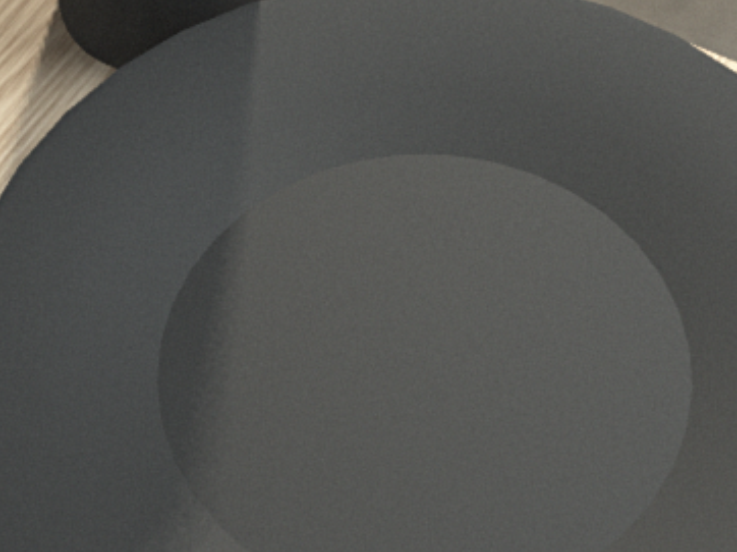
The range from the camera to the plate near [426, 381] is 51.3 centimetres.
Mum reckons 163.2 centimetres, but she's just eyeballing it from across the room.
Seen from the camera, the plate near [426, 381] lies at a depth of 51.3 centimetres.
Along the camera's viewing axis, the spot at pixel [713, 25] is 171.2 centimetres out.
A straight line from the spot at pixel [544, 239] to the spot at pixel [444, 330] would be 3.8 centimetres long.
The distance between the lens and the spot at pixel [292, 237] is 53.8 centimetres.
